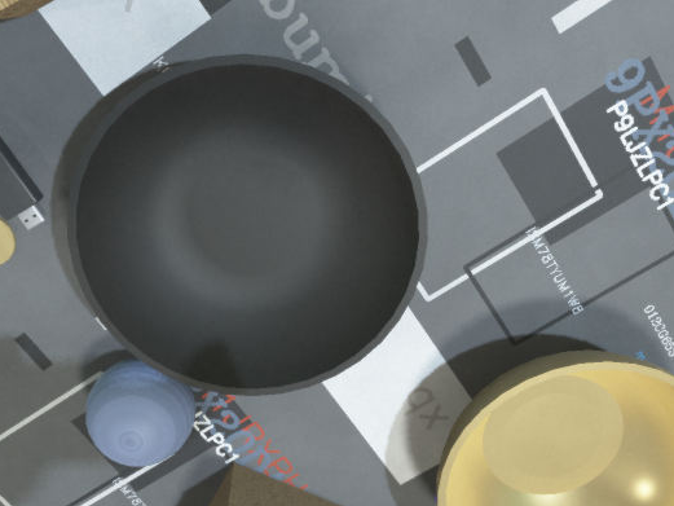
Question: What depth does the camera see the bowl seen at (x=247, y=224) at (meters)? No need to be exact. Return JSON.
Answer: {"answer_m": 0.27}

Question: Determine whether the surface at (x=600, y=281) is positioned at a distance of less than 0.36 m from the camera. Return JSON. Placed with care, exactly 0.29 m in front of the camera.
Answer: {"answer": true}

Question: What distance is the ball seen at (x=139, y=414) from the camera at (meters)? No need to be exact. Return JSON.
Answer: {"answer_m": 0.26}

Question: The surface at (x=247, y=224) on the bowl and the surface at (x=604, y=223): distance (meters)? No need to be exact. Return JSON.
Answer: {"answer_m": 0.14}

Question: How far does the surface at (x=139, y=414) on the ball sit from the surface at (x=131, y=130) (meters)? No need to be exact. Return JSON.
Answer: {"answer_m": 0.1}

